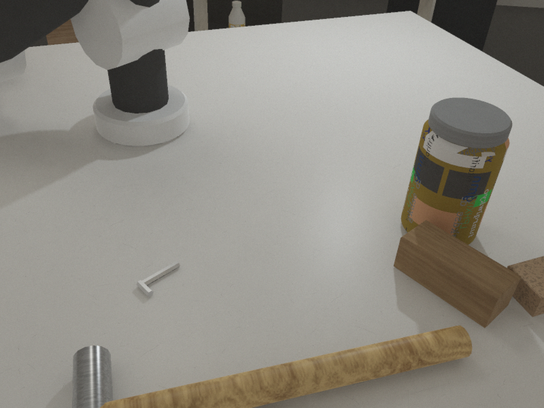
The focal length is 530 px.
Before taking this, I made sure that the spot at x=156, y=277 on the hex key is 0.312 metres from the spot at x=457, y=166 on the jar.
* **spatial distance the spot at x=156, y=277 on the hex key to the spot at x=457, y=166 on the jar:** 0.312 metres
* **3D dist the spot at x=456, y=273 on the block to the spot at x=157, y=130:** 0.422 metres
